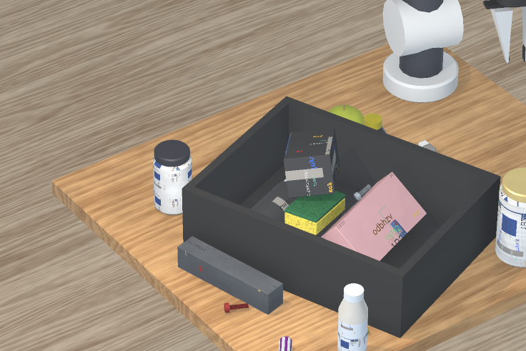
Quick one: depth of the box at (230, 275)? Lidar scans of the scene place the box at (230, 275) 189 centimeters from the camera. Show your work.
Depth = 189.0 cm (as stated)
So the depth is 189.0 cm.
